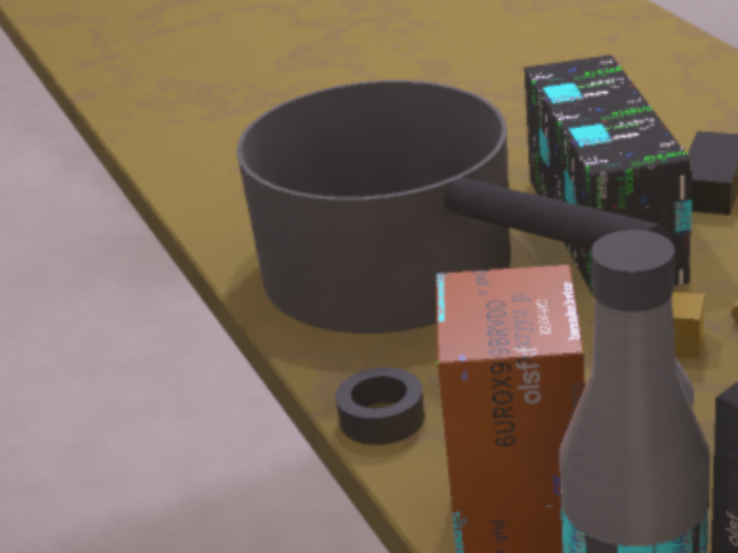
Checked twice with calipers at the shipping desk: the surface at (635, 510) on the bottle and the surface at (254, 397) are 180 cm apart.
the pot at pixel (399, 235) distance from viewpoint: 84 cm
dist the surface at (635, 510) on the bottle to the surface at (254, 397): 180 cm
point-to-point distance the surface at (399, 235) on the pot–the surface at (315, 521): 125 cm
